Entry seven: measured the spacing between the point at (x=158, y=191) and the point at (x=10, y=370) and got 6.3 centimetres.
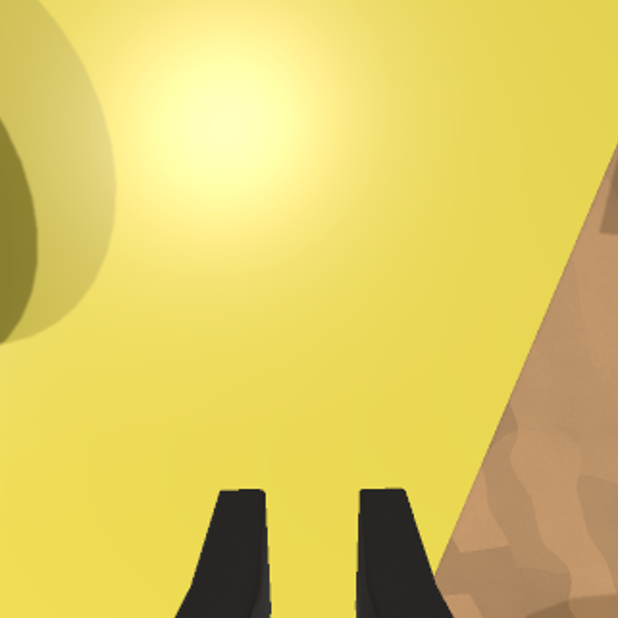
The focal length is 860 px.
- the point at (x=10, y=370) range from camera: 20.4 centimetres
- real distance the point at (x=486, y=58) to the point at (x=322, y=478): 9.5 centimetres
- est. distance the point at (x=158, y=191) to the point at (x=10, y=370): 6.3 centimetres
